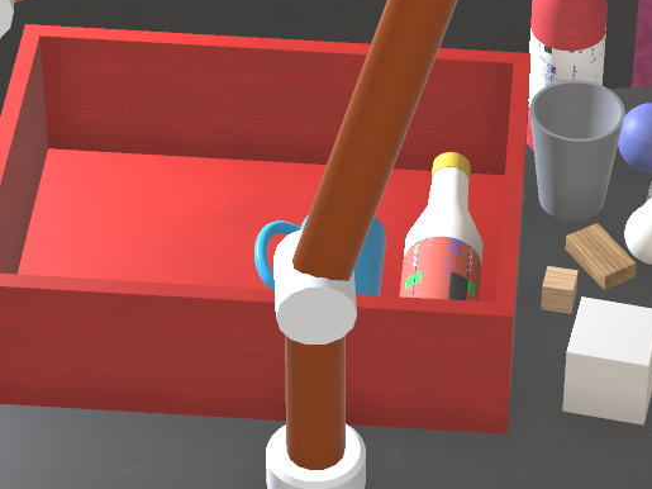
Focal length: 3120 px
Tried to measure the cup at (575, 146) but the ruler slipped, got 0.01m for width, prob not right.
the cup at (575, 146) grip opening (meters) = 0.07
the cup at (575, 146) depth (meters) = 2.43
